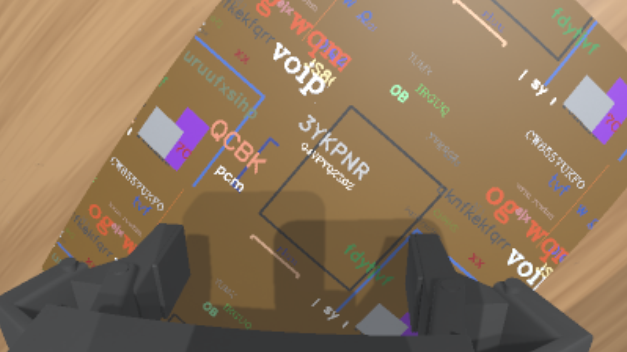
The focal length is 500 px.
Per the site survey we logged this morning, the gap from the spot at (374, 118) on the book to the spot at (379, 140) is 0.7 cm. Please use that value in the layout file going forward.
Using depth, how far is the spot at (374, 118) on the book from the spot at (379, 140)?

0.7 cm.

